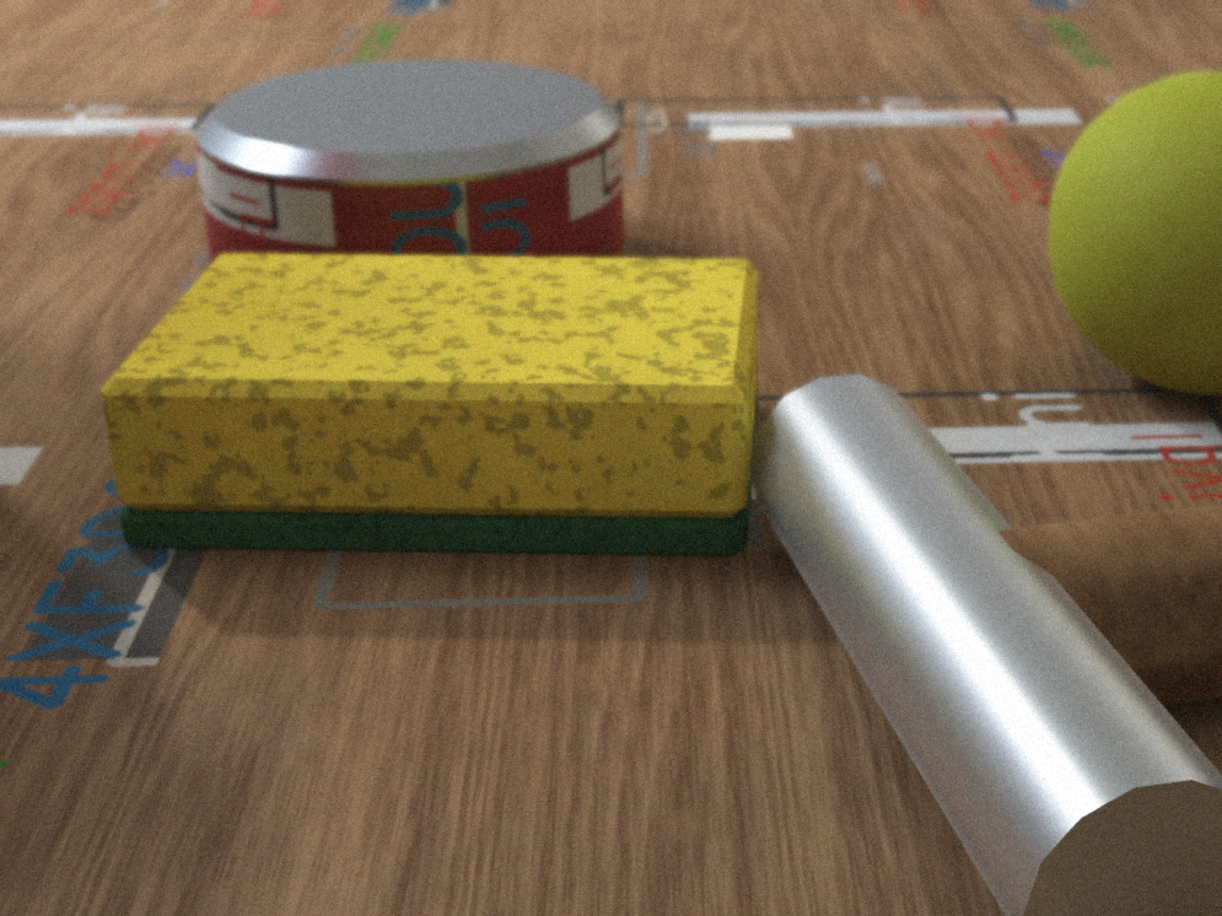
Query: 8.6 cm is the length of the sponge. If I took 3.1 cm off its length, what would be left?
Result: 5.5 cm
